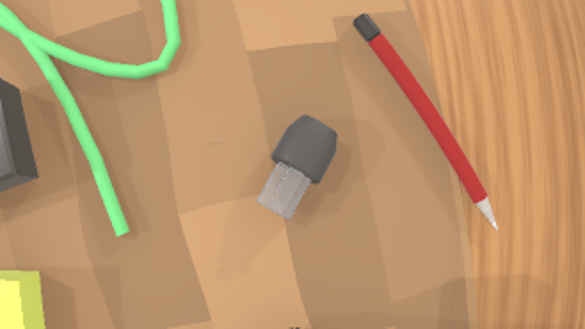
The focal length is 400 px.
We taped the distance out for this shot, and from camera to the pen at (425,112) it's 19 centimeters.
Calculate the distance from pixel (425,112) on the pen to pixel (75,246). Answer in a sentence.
It comes to 17.5 centimeters.
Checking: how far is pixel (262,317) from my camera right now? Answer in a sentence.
The depth is 17.4 centimeters.
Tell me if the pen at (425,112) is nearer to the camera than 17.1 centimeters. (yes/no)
No
